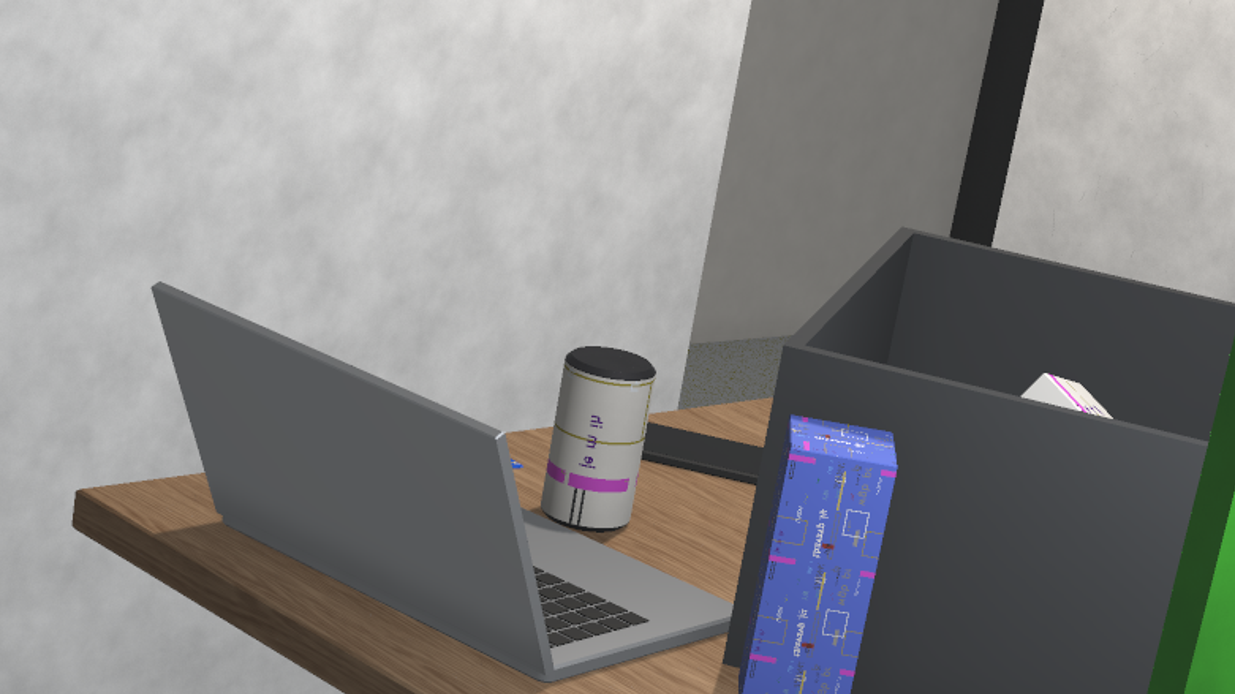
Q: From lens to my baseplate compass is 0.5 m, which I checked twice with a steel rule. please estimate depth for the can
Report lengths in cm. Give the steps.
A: Real size ≈ 13.3 cm
Edges: (581, 530), (613, 348)
Size in the image = √((613 - 581)² + (530 - 348)²) = 185 px
Focal length ≈ 3060 px
Depth = focal length · real size / size in the image = 3060 · 13.3 / 185 = 220.0 cm
